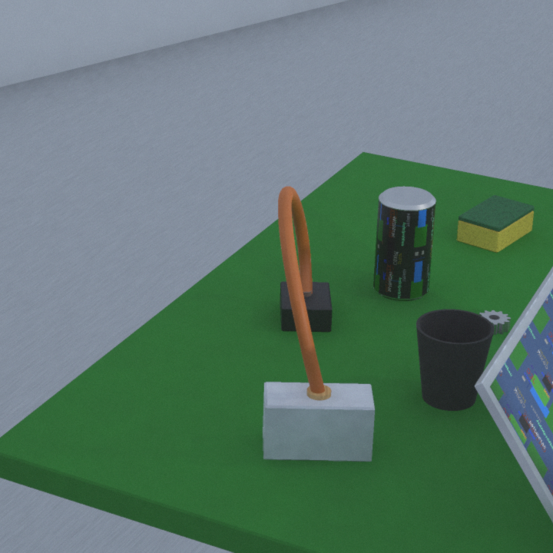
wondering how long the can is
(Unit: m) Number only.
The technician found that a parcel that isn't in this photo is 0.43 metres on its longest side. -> 0.13
